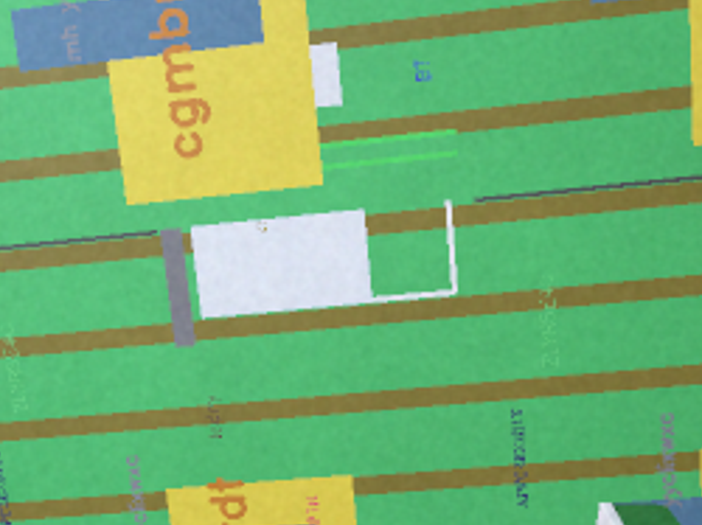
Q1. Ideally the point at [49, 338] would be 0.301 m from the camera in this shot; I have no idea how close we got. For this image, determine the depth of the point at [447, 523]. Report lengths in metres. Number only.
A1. 0.358

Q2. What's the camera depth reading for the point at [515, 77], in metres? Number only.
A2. 0.338

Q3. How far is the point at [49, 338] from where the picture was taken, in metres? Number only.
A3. 0.351

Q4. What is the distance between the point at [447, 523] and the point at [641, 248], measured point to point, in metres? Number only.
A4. 0.116

